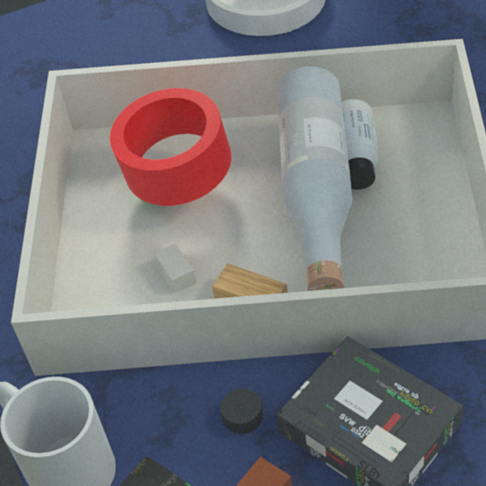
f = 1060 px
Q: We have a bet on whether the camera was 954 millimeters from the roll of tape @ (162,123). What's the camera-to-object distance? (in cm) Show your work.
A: True size ≈ 9.8 cm
Opposite edges: (119, 164), (224, 129)
Size in pixels = sqrt((224 - 119)^2 + (164 - 129)^2) = 111 px
Distance from the camera = focal length * true size / size in pixels = 1060 * 9.8 / 111 = 93.6 cm
